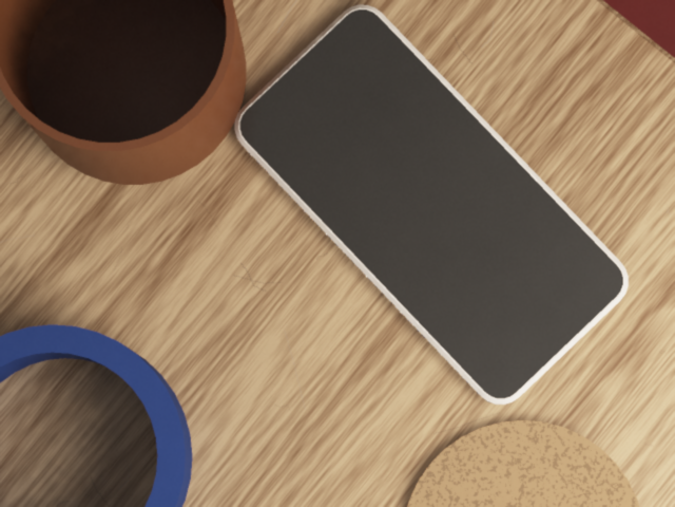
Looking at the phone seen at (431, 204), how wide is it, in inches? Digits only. 2.9
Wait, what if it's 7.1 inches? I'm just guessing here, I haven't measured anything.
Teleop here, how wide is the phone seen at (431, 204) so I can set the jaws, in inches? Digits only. 2.9
